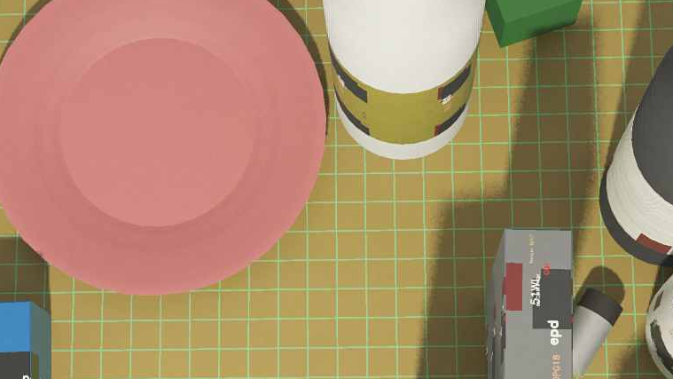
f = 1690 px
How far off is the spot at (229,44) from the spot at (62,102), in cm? 11.6
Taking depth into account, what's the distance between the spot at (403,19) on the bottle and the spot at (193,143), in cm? 28.3
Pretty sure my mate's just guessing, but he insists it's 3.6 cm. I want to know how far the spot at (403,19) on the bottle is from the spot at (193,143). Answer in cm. 28.3
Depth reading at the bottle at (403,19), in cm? 85.3
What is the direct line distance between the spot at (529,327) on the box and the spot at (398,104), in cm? 16.2
